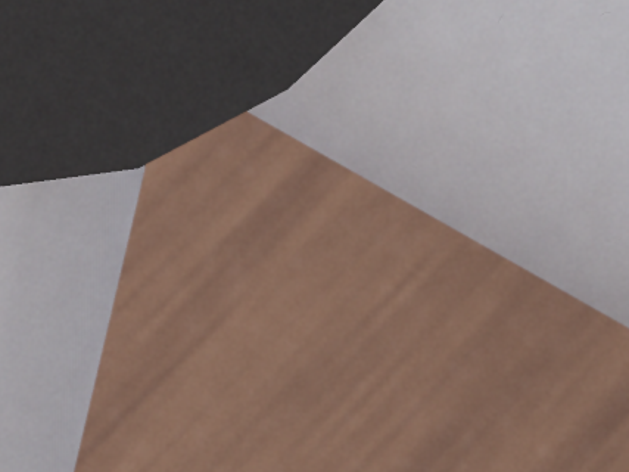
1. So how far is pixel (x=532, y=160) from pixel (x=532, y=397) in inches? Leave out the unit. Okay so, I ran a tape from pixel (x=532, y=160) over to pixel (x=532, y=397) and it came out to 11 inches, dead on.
11
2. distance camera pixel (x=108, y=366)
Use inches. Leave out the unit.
37
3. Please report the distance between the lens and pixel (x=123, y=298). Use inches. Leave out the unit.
37.4
